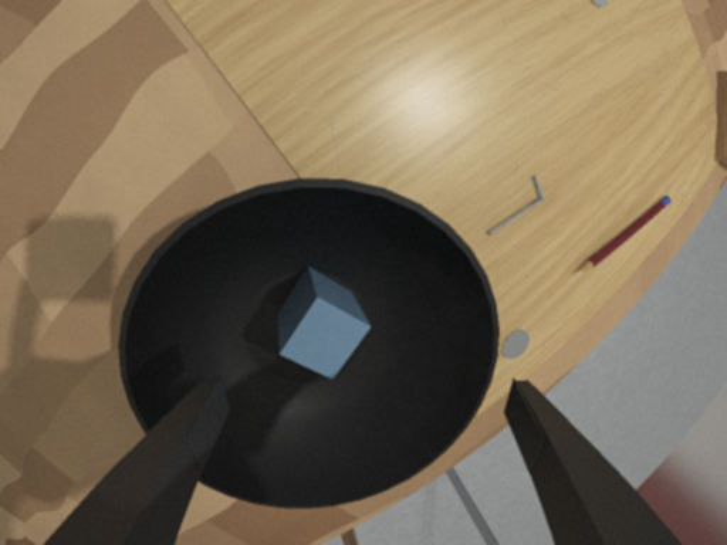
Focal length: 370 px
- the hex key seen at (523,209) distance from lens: 19.9 centimetres.
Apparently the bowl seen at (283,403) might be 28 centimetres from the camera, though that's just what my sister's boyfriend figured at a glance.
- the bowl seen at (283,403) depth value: 19.5 centimetres.
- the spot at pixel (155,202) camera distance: 15.6 centimetres.
